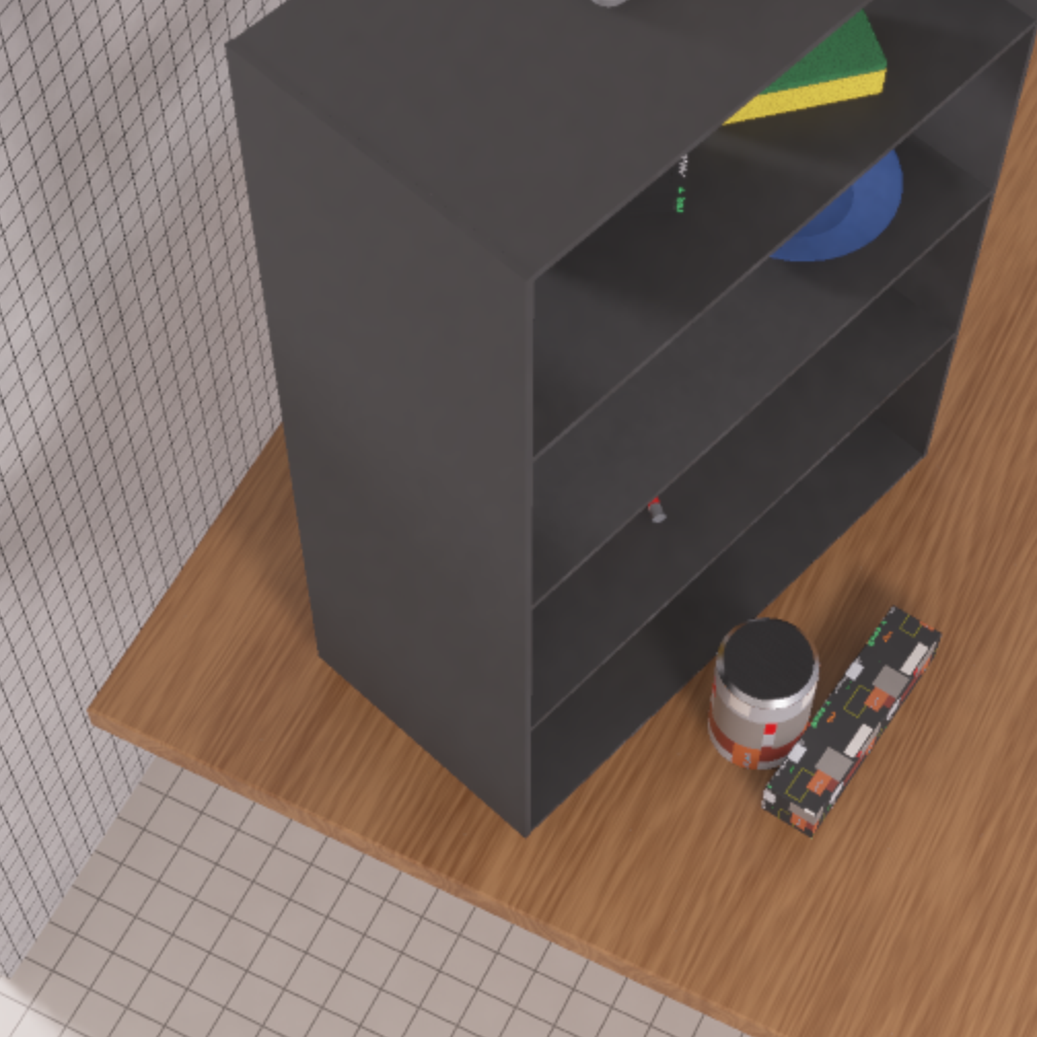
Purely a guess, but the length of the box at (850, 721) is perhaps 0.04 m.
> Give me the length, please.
approx. 0.19 m
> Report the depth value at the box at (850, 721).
approx. 1.83 m
